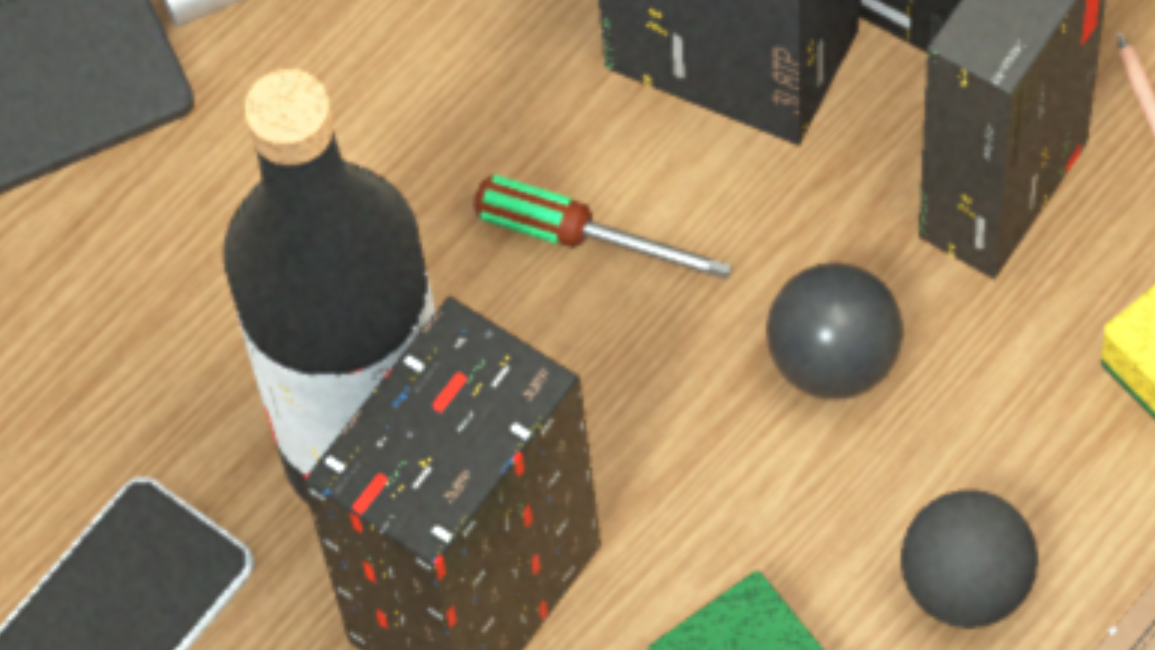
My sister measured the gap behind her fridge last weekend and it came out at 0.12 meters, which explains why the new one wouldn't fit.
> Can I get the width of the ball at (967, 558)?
roughly 0.05 meters
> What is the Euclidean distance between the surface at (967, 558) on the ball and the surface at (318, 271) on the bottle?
roughly 0.3 meters
